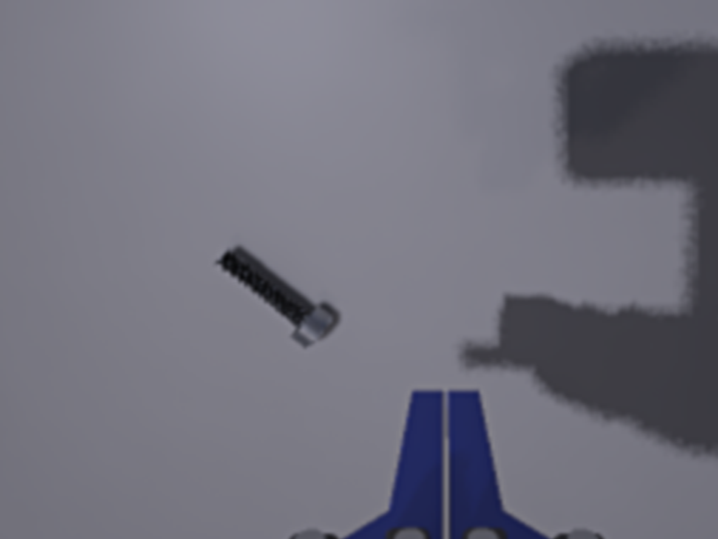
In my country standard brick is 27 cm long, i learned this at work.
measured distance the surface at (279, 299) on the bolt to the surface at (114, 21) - 10.8 cm.
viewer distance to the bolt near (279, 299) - 23.4 cm.
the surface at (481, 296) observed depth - 23.4 cm.
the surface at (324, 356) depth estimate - 25.1 cm.
